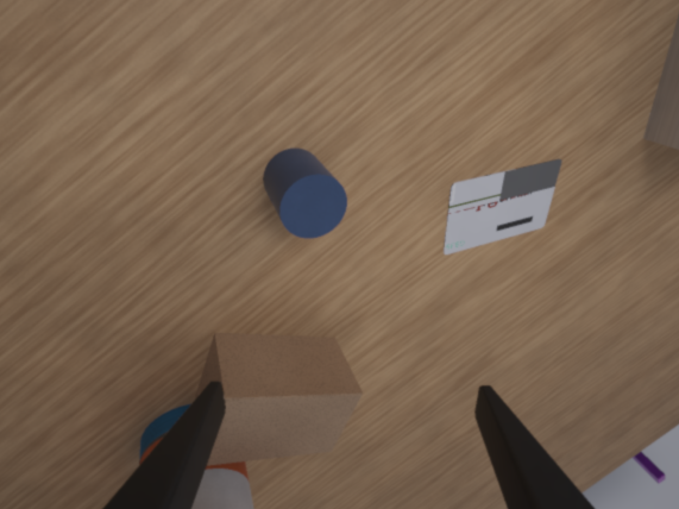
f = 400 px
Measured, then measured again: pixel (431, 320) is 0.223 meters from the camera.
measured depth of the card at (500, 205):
0.193 meters
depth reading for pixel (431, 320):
0.223 meters
